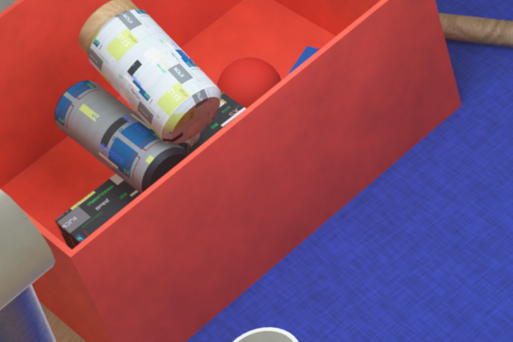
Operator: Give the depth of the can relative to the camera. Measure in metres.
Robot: It's 1.5 m away.
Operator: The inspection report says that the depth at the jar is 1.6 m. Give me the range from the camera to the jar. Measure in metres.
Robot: Using the given value, 1.6 m.
